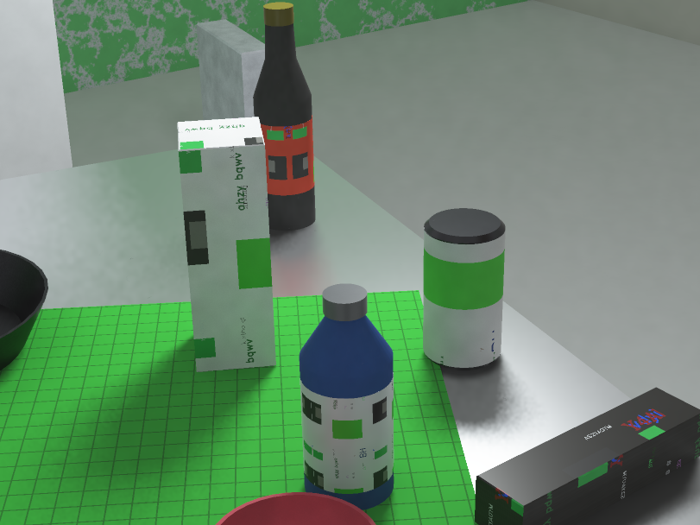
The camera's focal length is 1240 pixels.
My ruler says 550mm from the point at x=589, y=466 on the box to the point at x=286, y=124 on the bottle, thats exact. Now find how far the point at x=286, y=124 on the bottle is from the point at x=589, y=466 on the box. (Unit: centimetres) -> 55
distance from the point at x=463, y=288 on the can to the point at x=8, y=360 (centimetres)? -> 39.2
